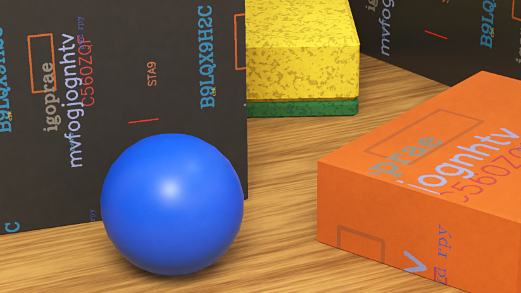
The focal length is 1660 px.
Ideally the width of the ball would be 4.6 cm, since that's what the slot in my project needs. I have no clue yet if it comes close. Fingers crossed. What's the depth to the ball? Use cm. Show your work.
Actual span ~ 4.2 cm
Edge pixels: (100, 204), (243, 204)
Span in the image = 243 - 100 = 143 px
Distance from the camera = focal length * actual span / span in the image = 1660 * 4.2 / 143 = 48.8 cm
